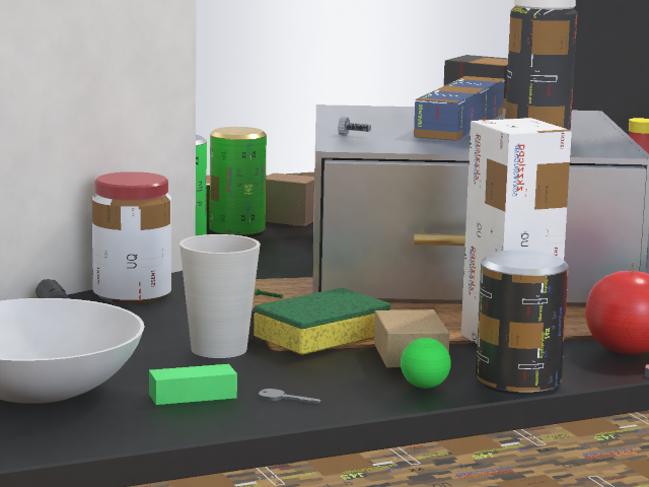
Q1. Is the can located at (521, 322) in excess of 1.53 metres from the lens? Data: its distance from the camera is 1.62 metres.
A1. yes

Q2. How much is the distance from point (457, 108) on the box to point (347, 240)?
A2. 0.23 metres

